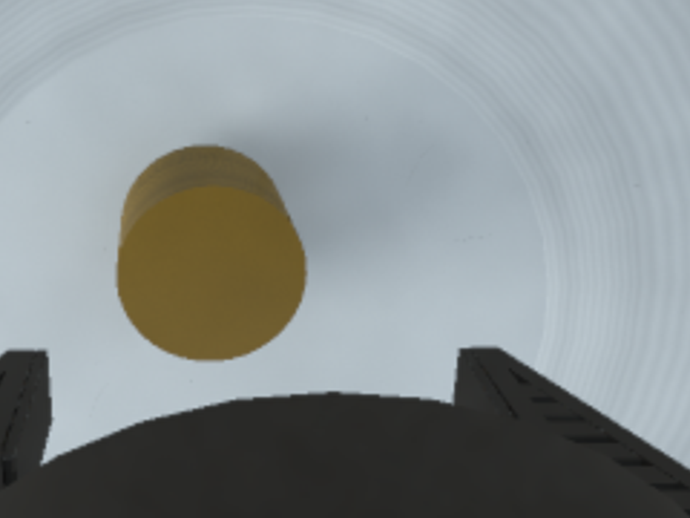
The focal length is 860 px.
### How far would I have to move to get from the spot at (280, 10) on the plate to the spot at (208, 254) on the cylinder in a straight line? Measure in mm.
Roughly 55 mm in a straight line.

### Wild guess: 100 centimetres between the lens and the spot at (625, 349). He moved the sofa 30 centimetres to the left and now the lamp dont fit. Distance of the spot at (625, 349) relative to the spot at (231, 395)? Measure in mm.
About 95 mm apart.

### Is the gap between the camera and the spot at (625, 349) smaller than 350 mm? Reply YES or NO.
YES

